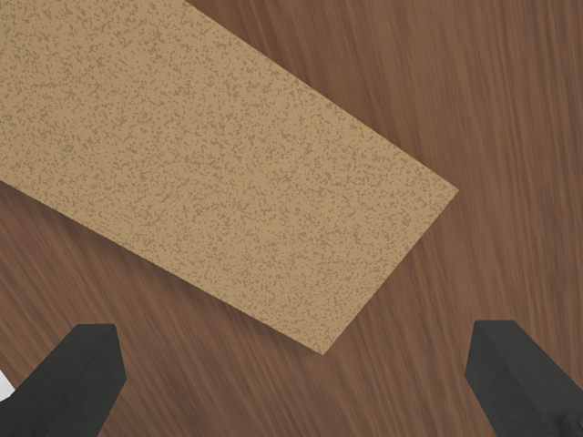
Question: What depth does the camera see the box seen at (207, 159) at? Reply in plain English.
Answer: That's 16.8 centimetres.

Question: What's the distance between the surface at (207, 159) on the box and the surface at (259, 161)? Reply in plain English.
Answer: My estimate is 2.1 centimetres.

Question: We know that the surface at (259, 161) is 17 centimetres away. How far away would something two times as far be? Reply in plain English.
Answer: That would be 34 centimetres.

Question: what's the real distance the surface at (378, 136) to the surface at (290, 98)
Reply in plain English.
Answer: Straight line: 3.9 centimetres.

